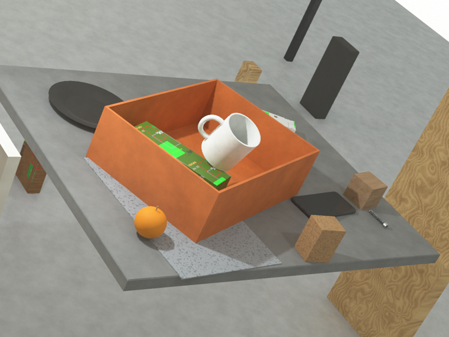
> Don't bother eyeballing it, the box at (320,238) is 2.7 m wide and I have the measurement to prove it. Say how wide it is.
2.7 m can't be right. It looks like about 0.08 m.
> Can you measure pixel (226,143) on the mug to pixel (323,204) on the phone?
0.36 m.
